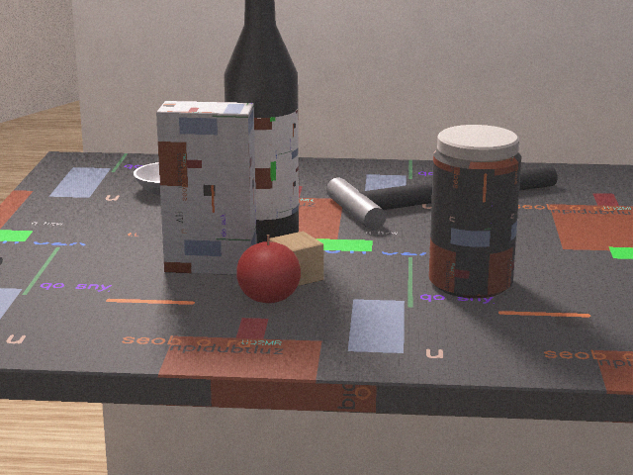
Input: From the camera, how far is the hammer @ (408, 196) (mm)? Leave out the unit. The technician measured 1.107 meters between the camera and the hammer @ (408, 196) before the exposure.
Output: 1107
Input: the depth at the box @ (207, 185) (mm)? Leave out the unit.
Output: 945
